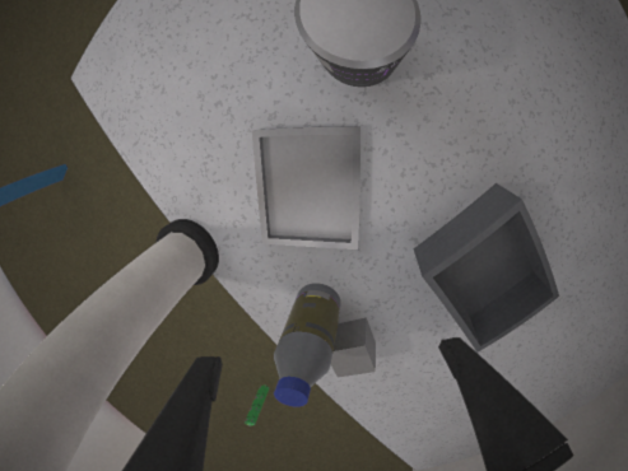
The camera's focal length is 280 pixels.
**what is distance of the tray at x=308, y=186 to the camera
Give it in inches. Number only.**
11

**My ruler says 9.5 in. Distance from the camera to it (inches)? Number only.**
9.5

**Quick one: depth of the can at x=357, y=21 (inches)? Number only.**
4.2

